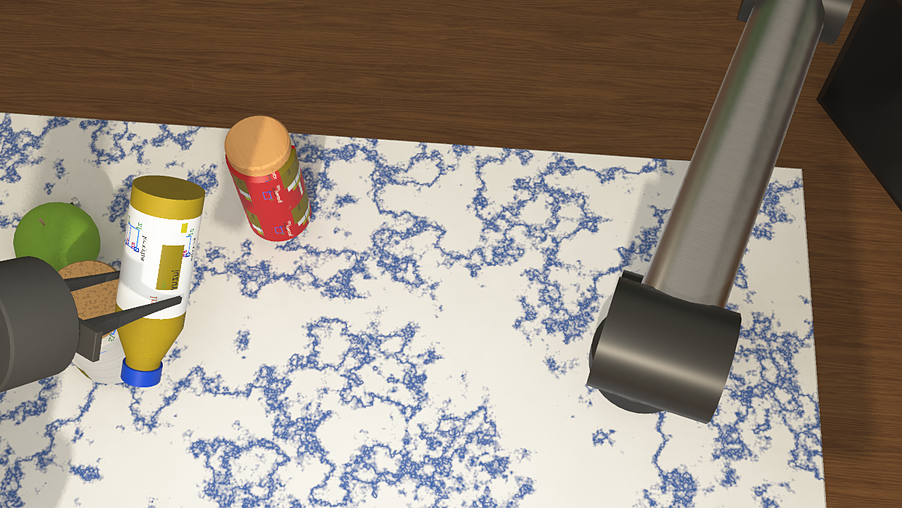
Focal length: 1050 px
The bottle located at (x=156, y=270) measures 5 cm across.
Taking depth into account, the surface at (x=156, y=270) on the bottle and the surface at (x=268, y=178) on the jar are 22 cm apart.
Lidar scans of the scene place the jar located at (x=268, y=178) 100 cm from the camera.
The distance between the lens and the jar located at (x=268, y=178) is 100 cm.
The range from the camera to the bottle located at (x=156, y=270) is 79 cm.
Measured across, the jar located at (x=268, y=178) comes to 6 cm.
